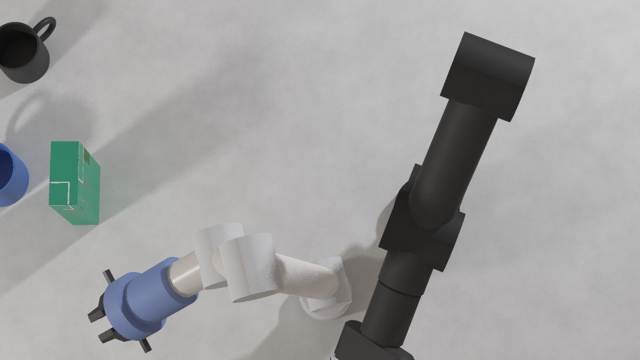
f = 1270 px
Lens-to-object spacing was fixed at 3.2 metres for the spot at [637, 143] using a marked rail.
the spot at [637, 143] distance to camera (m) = 3.2
